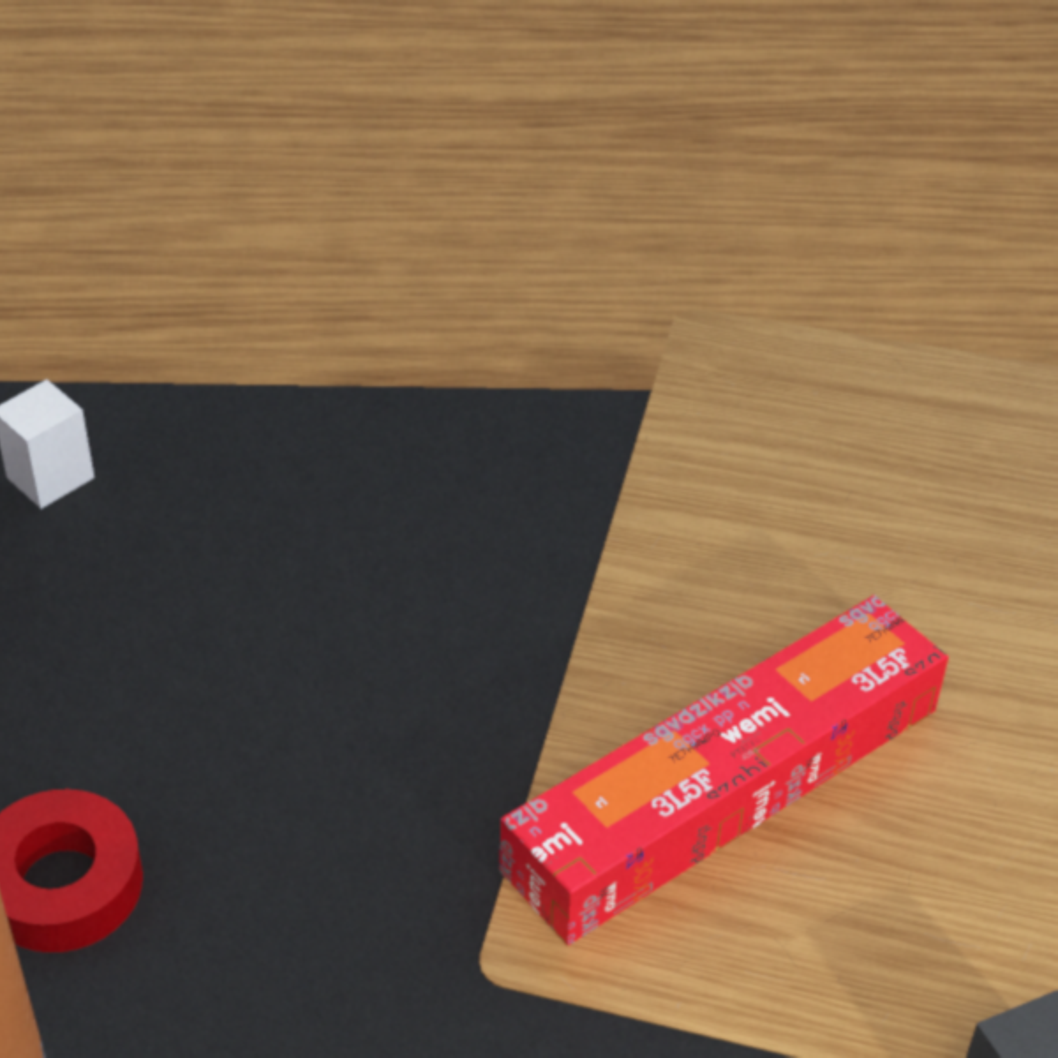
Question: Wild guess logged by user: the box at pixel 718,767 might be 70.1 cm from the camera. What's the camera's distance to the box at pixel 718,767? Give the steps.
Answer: Actual size ≈ 19.9 cm
Edge pixels: (519, 891), (922, 635)
Size in the image = √((922 - 519)² + (891 - 635)²) = 477 px
Focal length ≈ 2090 px
Depth = focal length · actual size / size in the image = 2090 · 19.9 / 477 = 87.2 cm
